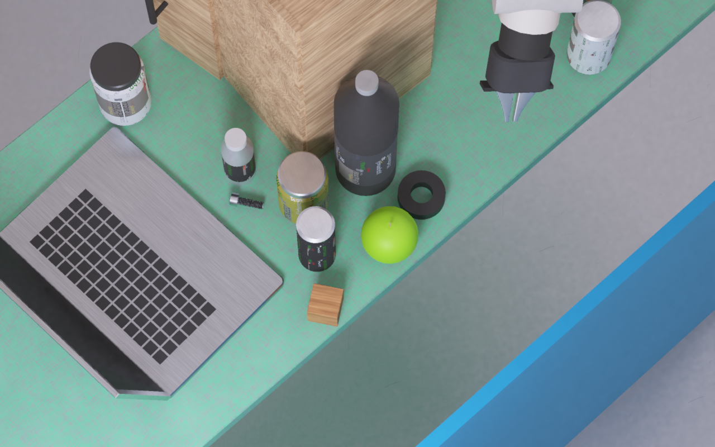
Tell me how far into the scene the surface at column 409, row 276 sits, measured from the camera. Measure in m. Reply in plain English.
Estimated at 3.77 metres.
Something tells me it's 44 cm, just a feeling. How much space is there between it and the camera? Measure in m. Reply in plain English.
The camera is 3.77 metres from the surface at column 409, row 276.
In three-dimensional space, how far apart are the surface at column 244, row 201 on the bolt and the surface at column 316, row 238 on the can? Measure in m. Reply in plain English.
About 0.19 metres.
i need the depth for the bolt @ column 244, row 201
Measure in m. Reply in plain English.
2.88 metres, roughly.
